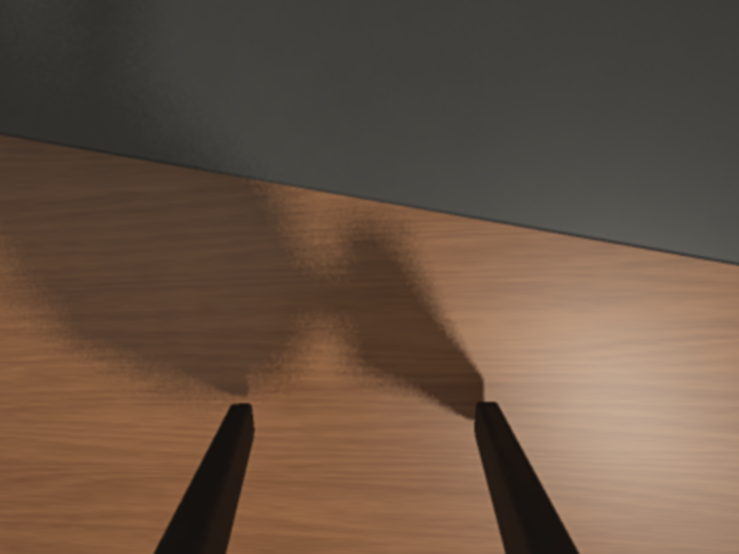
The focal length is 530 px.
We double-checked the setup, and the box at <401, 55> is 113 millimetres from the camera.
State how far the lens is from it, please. 113 millimetres
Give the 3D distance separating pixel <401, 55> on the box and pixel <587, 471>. 125 millimetres
